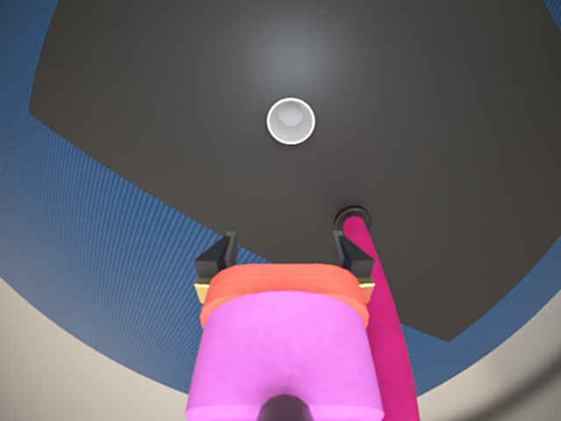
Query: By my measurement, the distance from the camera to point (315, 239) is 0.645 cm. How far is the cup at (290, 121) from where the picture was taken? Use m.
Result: 0.503 m
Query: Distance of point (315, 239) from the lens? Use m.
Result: Roughly 0.645 m. The 0.645 cm figure must have the wrong number or unit.
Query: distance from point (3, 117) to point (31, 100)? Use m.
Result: 2.048 m
